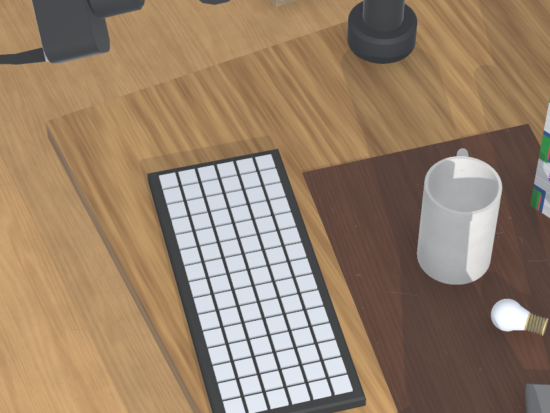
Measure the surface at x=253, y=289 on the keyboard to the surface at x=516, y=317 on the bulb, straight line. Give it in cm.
24 centimetres.

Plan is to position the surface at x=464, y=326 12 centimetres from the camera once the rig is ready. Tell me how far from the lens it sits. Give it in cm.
147 centimetres.

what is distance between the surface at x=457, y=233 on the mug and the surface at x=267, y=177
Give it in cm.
21 centimetres.

